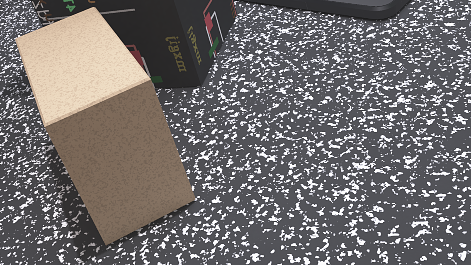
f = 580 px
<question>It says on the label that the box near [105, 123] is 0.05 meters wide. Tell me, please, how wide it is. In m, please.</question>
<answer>0.05 meters.</answer>
